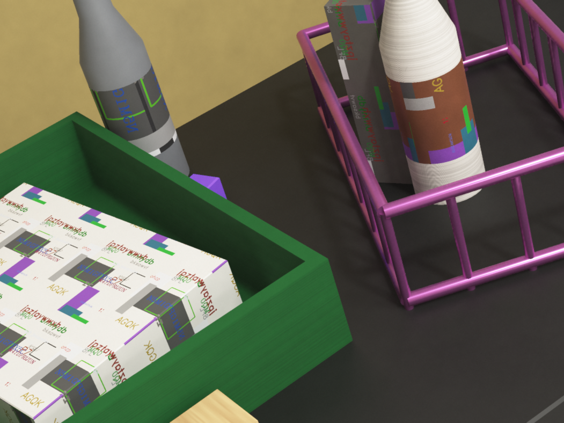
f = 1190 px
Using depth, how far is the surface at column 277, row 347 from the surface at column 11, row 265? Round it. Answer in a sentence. The surface at column 277, row 347 and the surface at column 11, row 265 are 26 cm apart.
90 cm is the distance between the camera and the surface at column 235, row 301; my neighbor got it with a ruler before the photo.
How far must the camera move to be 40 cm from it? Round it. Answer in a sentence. That would be 50 cm.
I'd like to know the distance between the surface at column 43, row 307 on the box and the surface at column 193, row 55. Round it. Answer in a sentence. Going straight from the surface at column 43, row 307 on the box to the surface at column 193, row 55 covers 72 cm.
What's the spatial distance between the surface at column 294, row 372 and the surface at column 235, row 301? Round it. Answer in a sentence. From the surface at column 294, row 372 to the surface at column 235, row 301 it is 9 cm.
